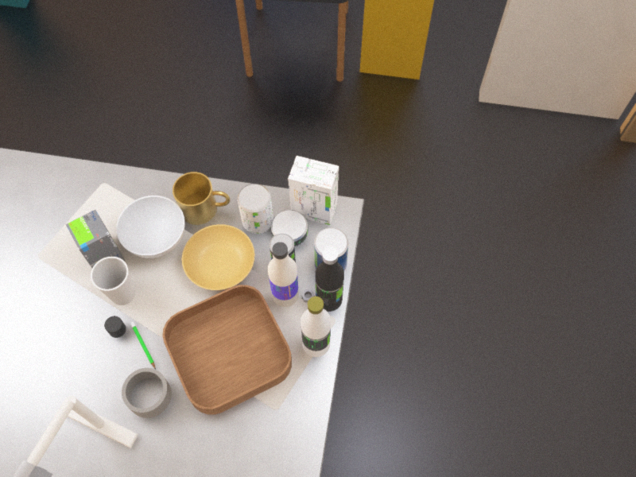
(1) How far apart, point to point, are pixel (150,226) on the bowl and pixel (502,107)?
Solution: Around 1.74 m
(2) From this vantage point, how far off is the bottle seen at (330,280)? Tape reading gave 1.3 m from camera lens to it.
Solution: 1.3 m
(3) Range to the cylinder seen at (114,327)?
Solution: Around 1.38 m
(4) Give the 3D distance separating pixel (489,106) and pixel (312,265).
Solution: Around 1.45 m
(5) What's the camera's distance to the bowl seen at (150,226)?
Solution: Around 1.51 m
